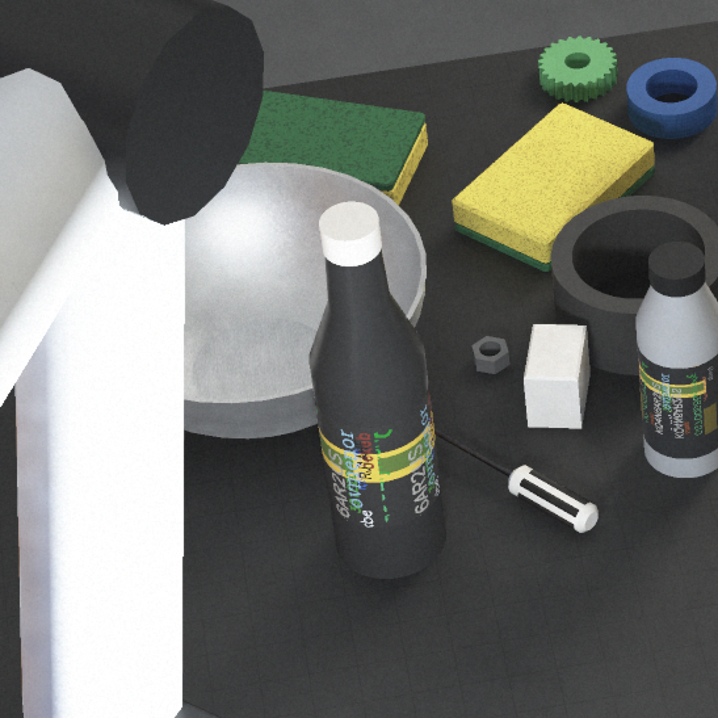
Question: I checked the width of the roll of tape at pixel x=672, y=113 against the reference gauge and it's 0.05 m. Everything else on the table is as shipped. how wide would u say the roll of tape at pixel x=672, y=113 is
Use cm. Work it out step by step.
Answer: Actual size ≈ 5.0 cm, as given
Answer: 5.0 cm
